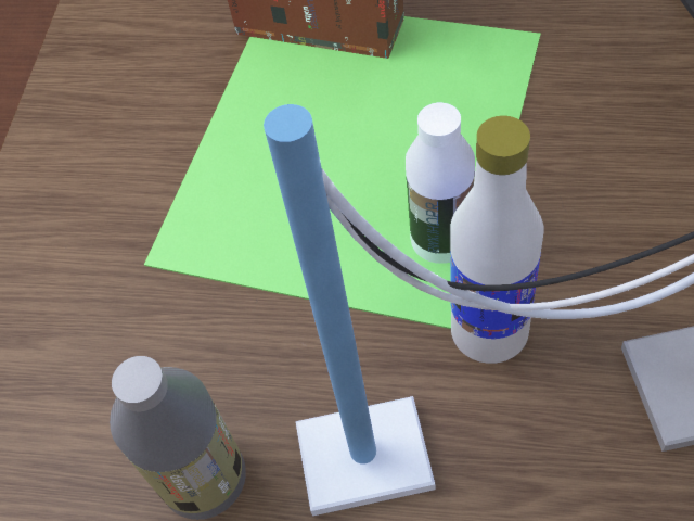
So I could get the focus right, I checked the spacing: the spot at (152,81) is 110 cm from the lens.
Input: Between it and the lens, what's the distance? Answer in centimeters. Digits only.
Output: 110
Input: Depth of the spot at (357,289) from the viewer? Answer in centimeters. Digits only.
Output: 91.5
